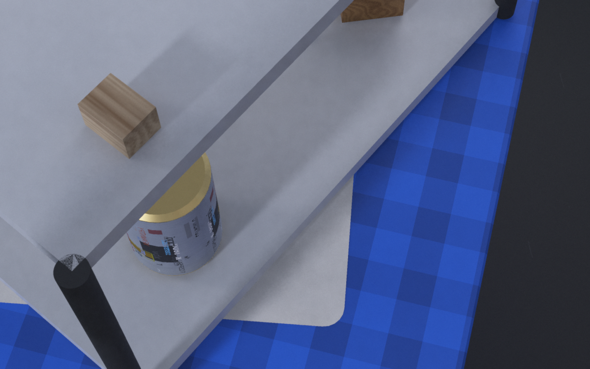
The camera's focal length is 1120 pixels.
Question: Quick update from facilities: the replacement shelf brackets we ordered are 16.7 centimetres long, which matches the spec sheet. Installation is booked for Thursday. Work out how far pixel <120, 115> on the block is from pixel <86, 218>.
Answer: 6 centimetres

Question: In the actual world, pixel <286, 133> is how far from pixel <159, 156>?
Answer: 31 centimetres

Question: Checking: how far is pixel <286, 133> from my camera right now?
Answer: 93.5 centimetres

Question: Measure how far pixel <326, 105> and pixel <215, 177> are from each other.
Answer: 11.3 centimetres

